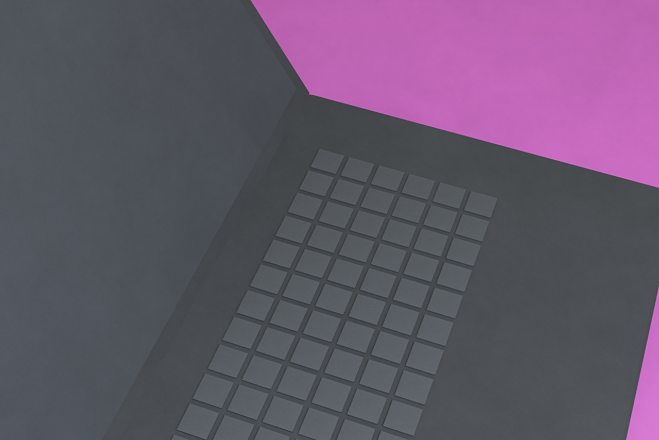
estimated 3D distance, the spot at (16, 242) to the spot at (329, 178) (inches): 8
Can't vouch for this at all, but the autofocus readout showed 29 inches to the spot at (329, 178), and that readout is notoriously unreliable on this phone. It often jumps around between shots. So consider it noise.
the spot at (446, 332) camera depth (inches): 24
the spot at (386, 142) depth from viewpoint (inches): 27
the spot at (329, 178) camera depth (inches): 27
